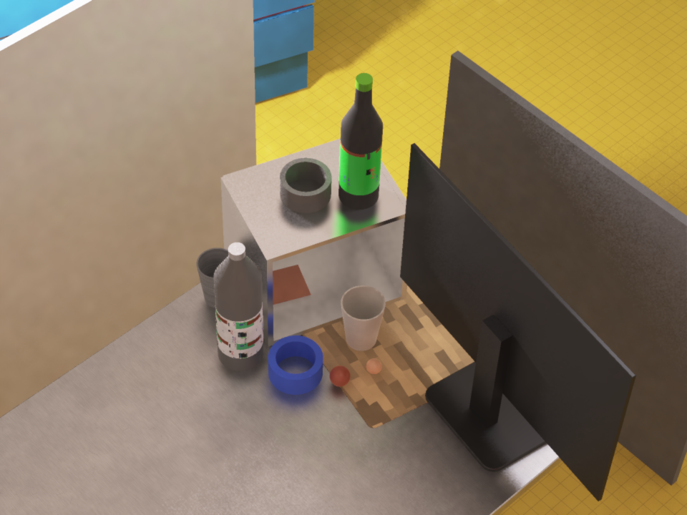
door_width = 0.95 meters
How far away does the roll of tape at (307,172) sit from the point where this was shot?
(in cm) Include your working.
Actual size ≈ 9.4 cm
Opposite edges: (280, 185), (330, 185)
Size in pixels = 330 - 280 = 50 px
Focal length ≈ 1650 px
Depth = focal length * actual size / size in pixels = 1650 * 9.4 / 50 = 310.2 cm
